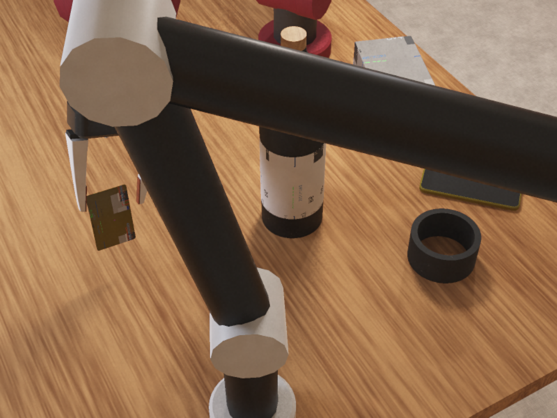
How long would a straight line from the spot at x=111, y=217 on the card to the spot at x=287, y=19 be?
50.5 centimetres
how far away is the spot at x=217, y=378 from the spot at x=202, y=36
55 centimetres
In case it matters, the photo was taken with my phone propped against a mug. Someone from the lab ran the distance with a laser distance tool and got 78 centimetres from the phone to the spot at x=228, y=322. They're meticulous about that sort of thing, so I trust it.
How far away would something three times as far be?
234 centimetres
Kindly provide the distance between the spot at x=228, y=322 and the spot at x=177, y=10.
38.7 centimetres
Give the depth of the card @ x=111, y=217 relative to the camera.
106.9 centimetres
